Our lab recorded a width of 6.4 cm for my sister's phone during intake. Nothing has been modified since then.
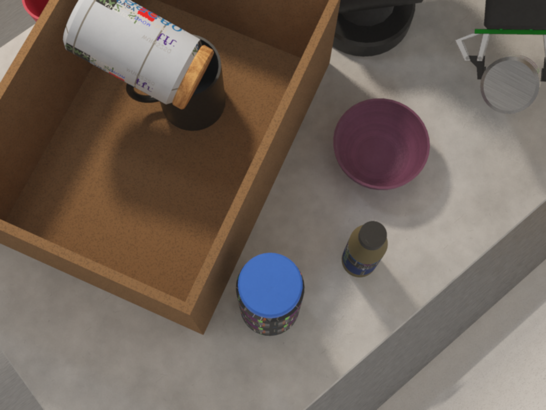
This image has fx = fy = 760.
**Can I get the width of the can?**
6.9 cm

